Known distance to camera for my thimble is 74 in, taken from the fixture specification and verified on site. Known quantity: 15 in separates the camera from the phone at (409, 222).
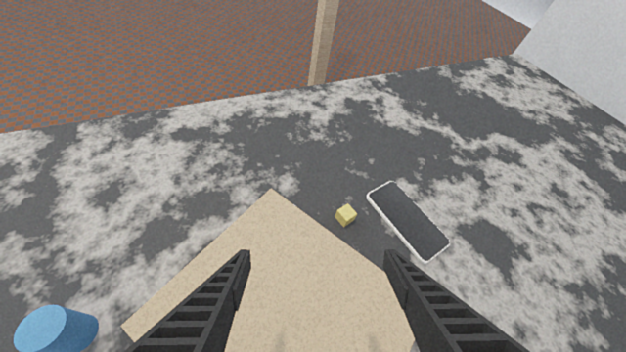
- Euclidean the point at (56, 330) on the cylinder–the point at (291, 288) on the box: 8 in
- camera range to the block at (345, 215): 14.1 in
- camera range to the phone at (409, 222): 15 in
